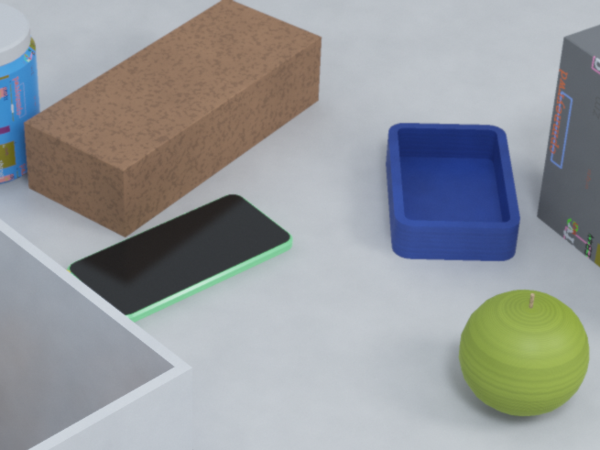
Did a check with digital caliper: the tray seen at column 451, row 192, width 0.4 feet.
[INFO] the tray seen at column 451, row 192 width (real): 0.4 feet.
